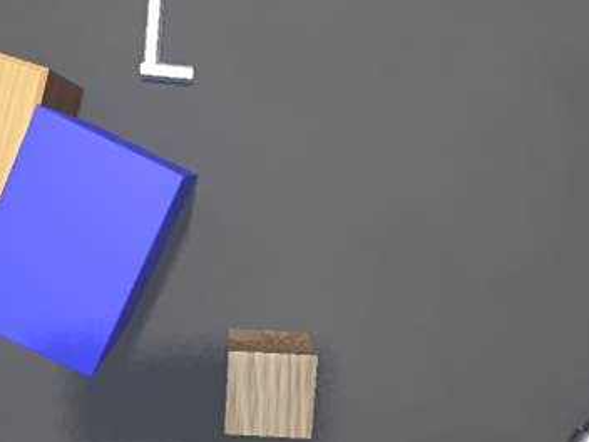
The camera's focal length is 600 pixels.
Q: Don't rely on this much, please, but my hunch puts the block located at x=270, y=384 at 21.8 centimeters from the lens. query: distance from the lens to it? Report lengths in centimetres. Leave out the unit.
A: 16.3
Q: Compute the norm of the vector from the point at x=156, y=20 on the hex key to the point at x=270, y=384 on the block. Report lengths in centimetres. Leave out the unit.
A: 10.5
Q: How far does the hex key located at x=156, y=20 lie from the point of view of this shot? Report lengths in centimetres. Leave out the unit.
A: 17.2
